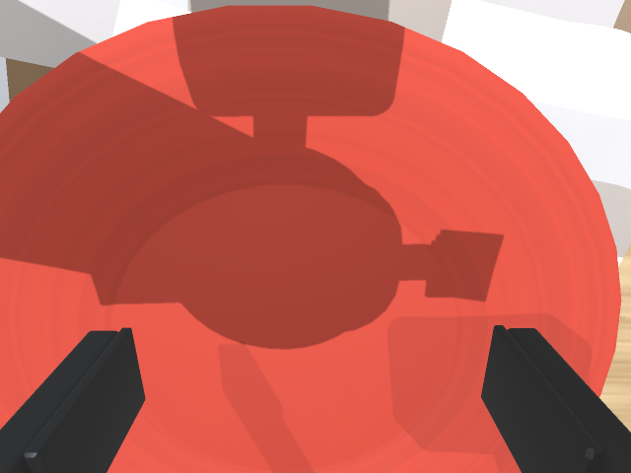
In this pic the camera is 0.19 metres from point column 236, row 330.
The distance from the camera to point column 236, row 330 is 0.19 metres.
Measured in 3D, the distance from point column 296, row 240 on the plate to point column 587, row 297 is 0.13 metres.
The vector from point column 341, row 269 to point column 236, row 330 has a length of 0.06 metres.
